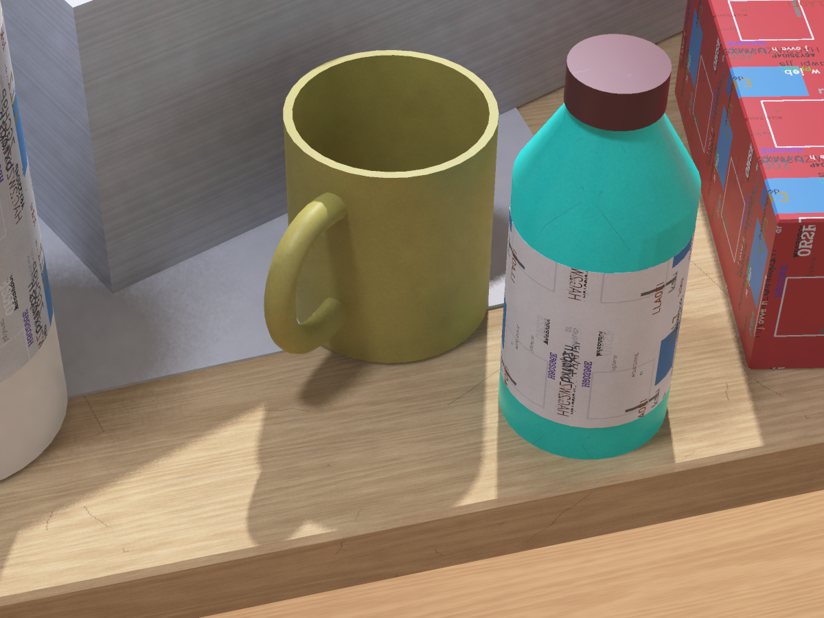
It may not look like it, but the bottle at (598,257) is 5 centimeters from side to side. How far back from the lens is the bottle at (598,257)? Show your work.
True size ~ 5.0 cm (given)
Edge pixels: (508, 233), (690, 259)
Apparent size = sqrt((690 - 508)**2 + (259 - 233)**2) = 184 px
Focal length ~ 1750 px
Distance = focal length * true size / apparent size = 1750 * 5.0 / 184 = 47.6 cm
